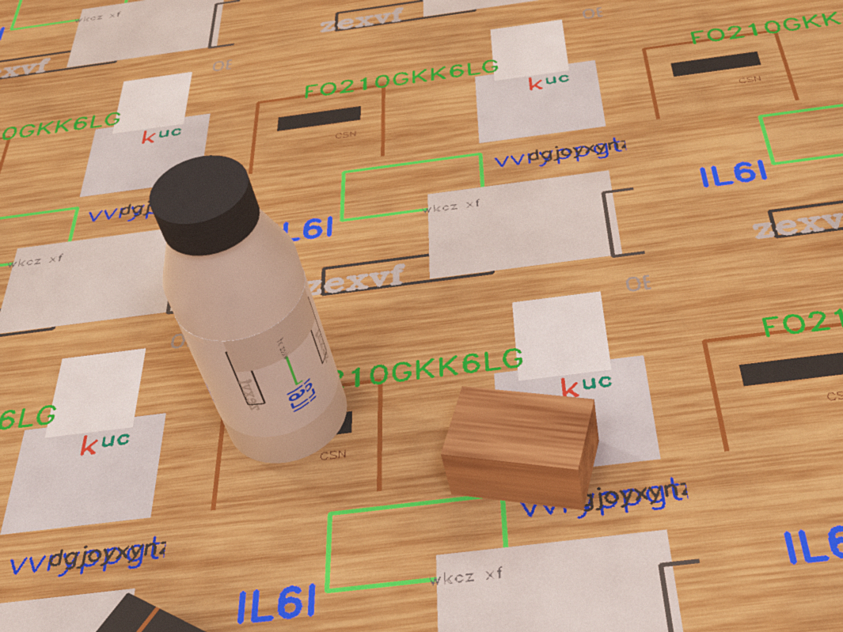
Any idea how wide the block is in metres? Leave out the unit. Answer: 0.049
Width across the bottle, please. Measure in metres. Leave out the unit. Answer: 0.042
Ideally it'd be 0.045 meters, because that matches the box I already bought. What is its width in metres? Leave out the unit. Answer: 0.042
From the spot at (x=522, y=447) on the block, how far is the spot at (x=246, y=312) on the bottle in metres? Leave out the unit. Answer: 0.096
